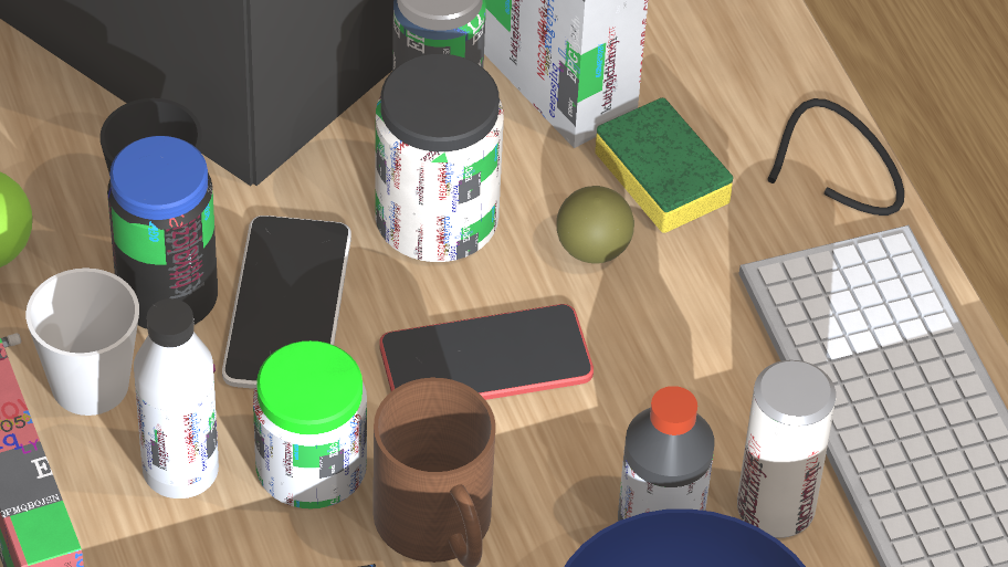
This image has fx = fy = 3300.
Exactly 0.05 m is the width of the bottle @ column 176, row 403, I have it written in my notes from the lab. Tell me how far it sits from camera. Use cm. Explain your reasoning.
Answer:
Actual size ≈ 5.0 cm (given)
Edge pixels: (136, 401), (214, 395)
Size in the image = √((214 − 136)² + (401 − 395)²) = 78 px
Depth = focal length × actual size / size in the image = 3300 × 5.0 / 78 = 211.5 cm
